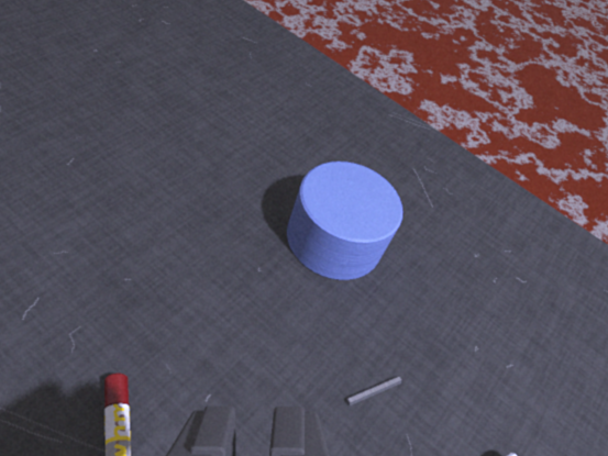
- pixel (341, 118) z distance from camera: 41.6 cm
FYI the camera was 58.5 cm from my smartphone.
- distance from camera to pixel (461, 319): 32.4 cm
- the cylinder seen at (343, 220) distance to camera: 29.9 cm
